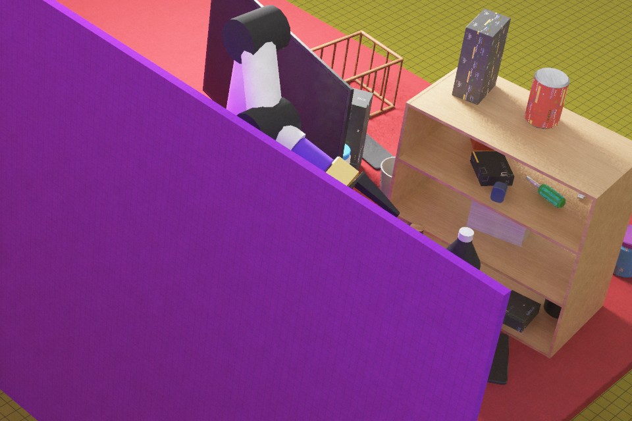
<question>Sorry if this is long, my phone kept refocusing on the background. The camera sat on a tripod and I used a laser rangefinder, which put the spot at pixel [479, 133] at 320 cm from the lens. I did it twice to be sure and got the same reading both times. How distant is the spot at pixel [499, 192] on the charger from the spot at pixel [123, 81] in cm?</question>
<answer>81 cm</answer>
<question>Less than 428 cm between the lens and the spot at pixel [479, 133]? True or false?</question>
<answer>True</answer>
